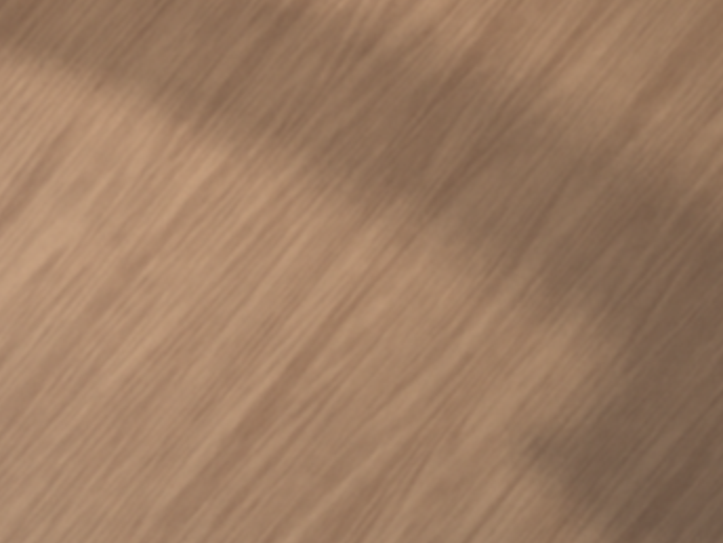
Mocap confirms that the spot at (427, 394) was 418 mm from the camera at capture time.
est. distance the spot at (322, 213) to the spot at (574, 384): 192 mm.
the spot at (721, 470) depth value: 464 mm.
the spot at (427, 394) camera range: 418 mm.
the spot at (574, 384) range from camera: 441 mm.
